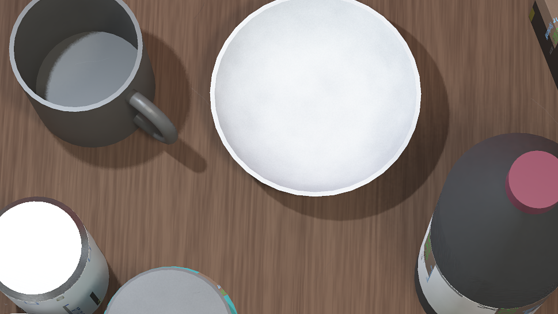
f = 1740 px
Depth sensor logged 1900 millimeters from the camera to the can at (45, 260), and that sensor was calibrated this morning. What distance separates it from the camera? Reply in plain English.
The answer is 1900 millimeters.

